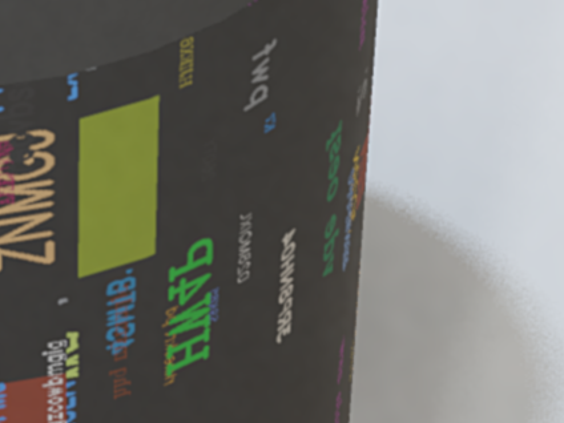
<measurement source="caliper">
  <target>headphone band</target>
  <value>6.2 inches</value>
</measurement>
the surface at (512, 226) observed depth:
22.7 inches.
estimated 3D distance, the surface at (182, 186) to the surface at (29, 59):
1 inch.
